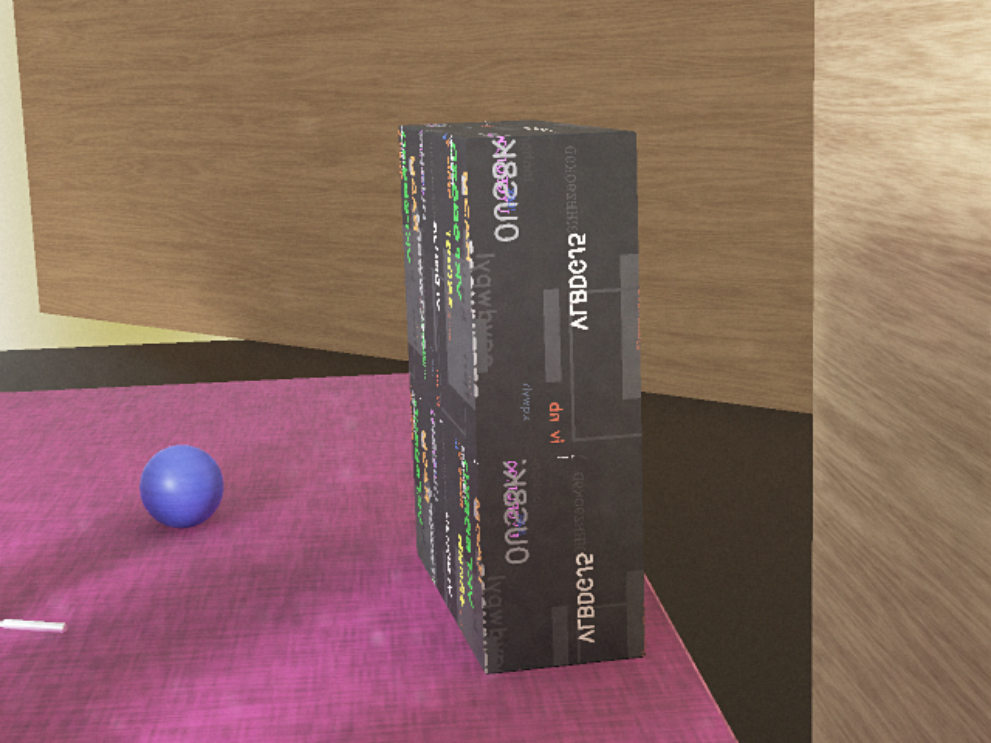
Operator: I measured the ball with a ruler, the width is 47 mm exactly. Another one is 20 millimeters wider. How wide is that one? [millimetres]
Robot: 67 millimeters.
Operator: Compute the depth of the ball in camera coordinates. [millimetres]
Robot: Approximately 915 millimeters.
